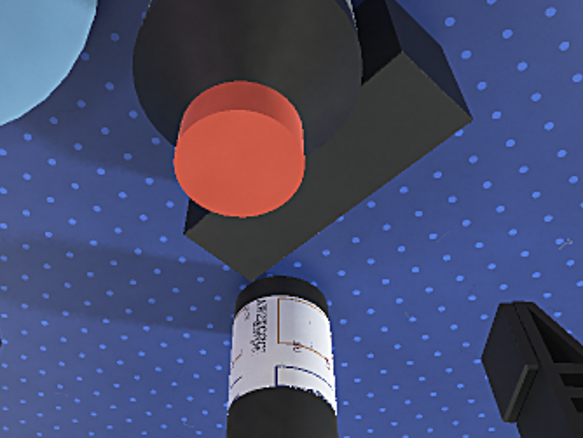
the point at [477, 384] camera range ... 43.5 cm.
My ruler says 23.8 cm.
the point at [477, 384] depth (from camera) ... 23.8 cm.
